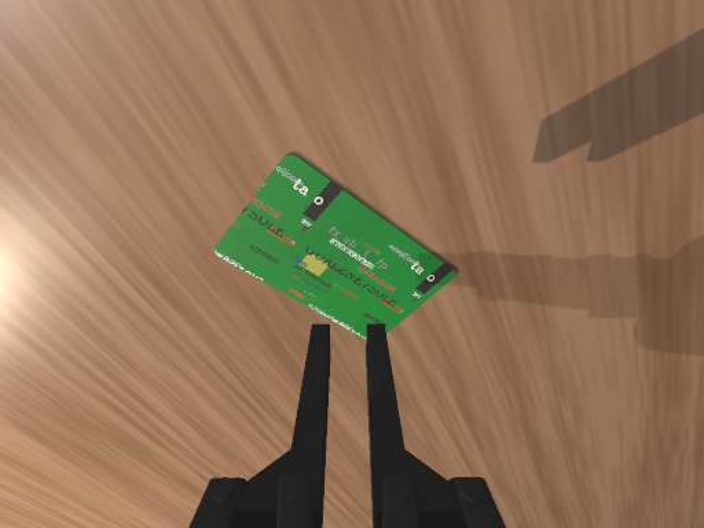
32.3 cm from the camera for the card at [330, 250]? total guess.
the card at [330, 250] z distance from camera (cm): 17.5
